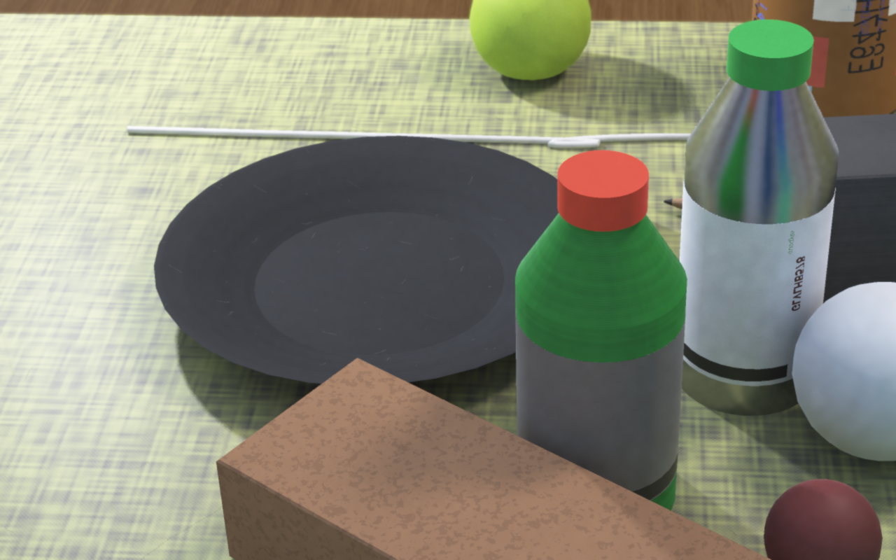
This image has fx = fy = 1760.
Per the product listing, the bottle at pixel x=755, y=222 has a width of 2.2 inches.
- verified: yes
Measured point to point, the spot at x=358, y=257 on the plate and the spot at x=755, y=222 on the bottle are 8.4 inches apart.
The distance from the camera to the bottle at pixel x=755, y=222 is 25.6 inches.
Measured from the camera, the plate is 31.4 inches away.
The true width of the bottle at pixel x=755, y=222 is 2.2 inches.
